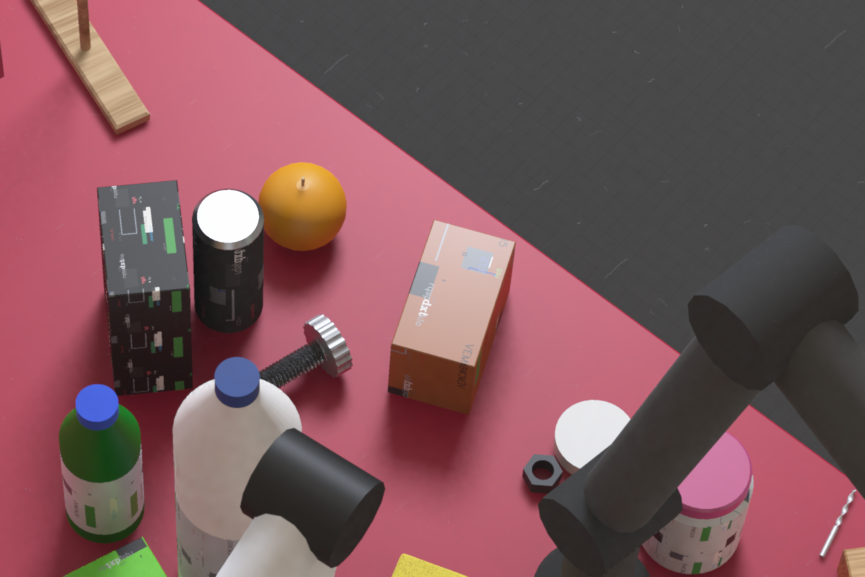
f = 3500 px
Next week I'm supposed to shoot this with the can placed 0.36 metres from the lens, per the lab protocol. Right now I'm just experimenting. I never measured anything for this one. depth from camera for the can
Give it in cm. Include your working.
Actual span: about 5.2 cm
Opposite edges: (193, 261), (263, 261)
Span in the image = 263 - 193 = 70 px
Depth = focal length * actual span / span in the image = 3500 * 5.2 / 70 = 260.0 cm
